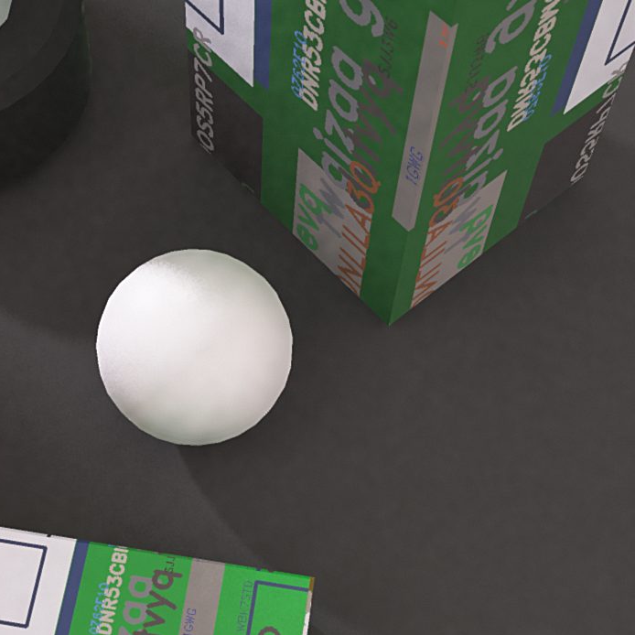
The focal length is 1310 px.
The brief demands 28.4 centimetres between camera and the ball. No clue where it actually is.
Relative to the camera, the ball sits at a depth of 26.6 centimetres.
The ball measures 4.2 centimetres across.
